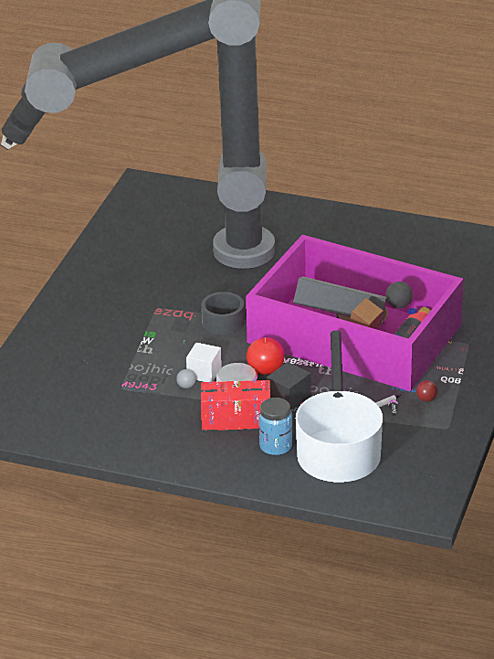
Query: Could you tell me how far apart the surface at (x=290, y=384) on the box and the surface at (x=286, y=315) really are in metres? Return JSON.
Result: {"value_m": 0.19}
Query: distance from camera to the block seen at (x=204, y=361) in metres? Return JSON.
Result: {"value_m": 4.48}
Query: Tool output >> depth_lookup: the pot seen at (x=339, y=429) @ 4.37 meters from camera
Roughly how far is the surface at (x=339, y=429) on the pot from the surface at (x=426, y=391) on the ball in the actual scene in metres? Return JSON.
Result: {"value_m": 0.2}
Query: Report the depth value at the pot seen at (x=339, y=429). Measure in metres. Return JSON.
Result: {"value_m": 4.37}
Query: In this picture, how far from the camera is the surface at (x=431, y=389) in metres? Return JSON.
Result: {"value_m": 4.42}
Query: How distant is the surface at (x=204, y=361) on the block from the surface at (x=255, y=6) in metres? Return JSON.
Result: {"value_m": 0.74}
